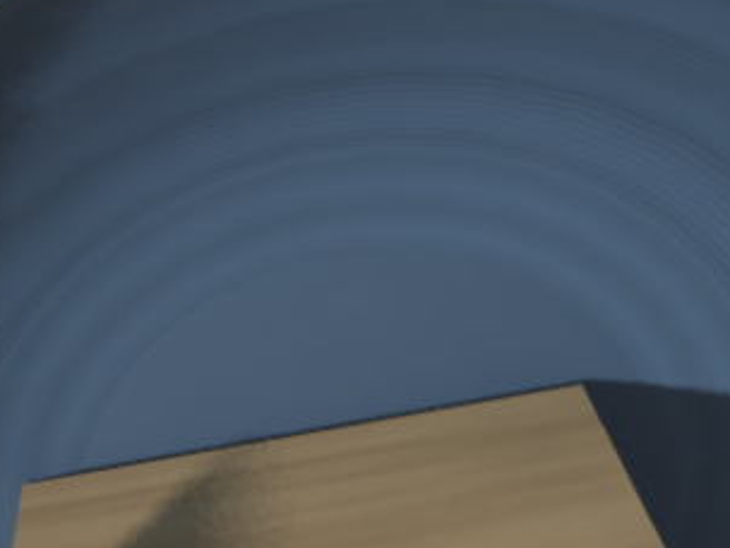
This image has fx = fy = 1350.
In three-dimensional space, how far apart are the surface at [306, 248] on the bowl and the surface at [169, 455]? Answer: 3.2 cm
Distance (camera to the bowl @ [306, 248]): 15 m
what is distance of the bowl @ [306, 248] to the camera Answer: About 15 cm, going by the photo. Is 15 m a typo?
